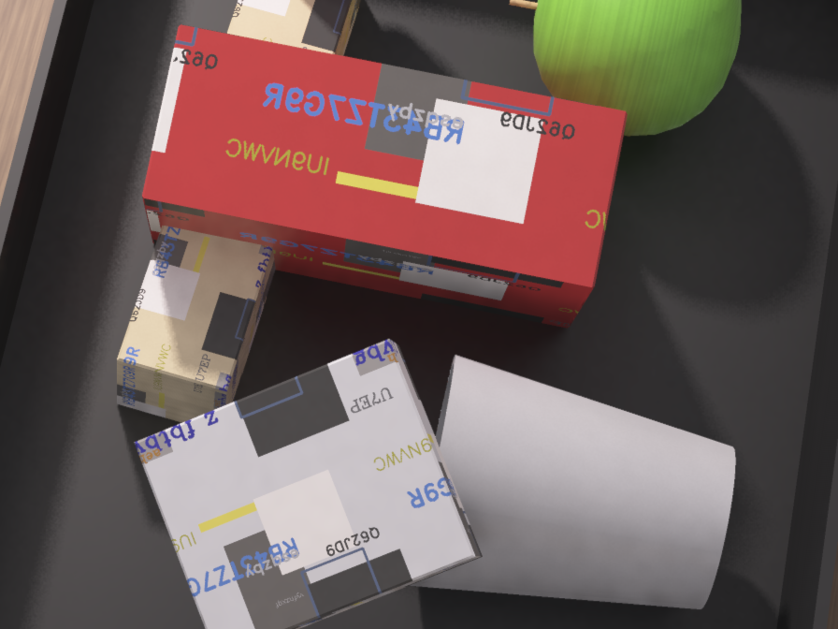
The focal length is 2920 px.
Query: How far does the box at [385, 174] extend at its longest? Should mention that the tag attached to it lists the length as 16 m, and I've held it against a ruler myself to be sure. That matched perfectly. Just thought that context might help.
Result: 16 m can't be right. It looks like about 15.7 centimeters.
